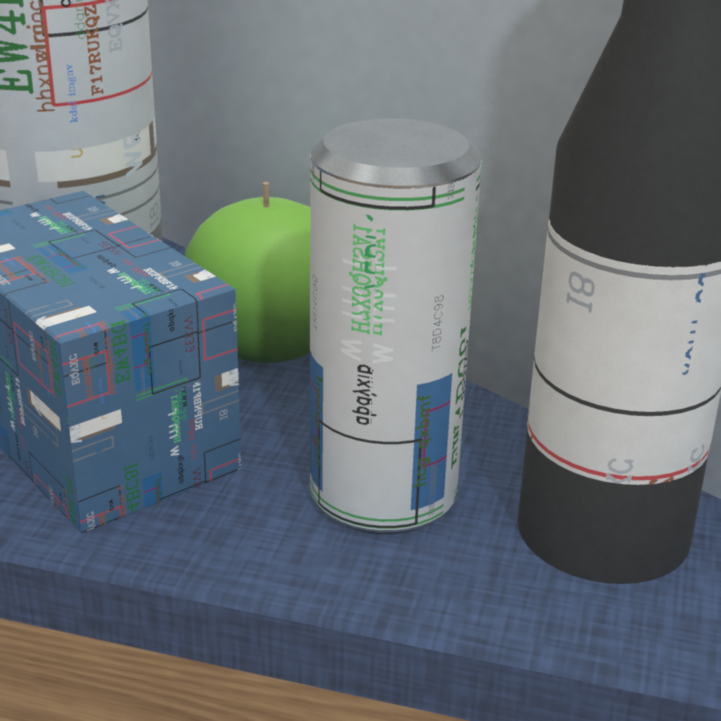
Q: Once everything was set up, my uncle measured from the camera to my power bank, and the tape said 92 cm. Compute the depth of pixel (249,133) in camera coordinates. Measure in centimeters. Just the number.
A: 56.2
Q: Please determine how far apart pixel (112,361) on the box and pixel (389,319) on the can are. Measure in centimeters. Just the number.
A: 9.3
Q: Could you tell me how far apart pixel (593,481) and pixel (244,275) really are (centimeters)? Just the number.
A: 17.1
